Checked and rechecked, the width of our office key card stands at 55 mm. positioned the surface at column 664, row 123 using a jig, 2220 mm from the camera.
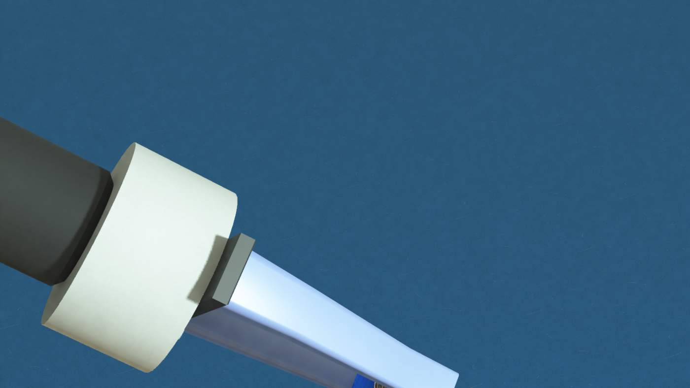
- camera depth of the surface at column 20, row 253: 298 mm
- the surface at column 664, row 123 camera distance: 2220 mm
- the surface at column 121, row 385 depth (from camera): 1552 mm
